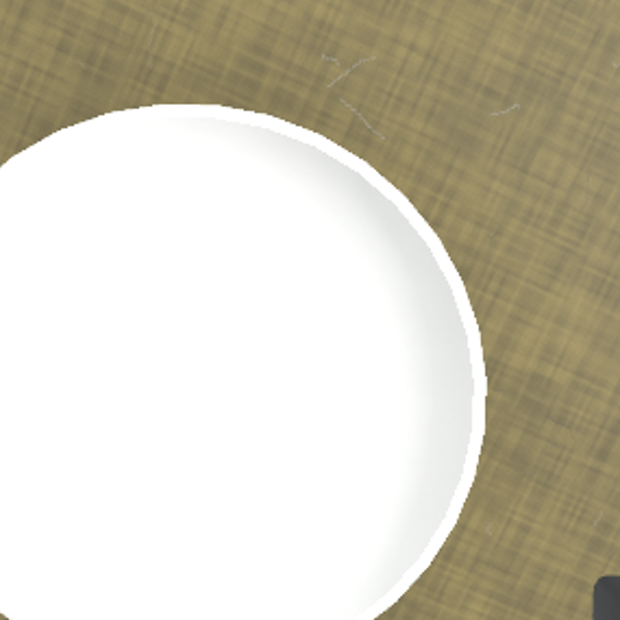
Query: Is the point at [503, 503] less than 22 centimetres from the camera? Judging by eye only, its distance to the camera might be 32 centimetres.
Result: no
